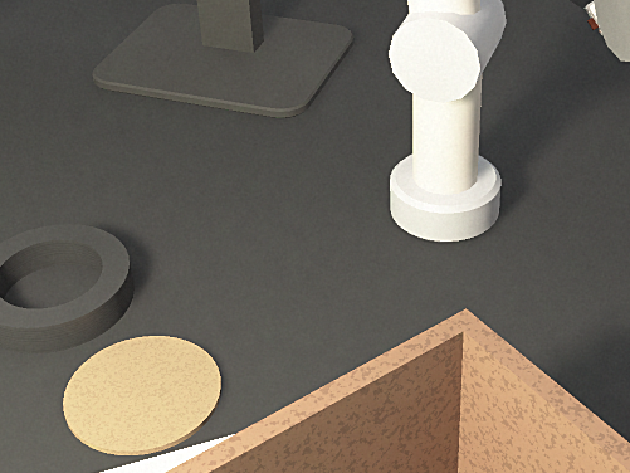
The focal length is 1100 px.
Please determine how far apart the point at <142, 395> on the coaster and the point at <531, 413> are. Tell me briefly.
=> My estimate is 0.277m.
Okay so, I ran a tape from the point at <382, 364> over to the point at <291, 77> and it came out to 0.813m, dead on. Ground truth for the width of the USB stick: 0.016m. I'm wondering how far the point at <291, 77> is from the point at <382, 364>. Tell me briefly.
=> I get 0.813m.
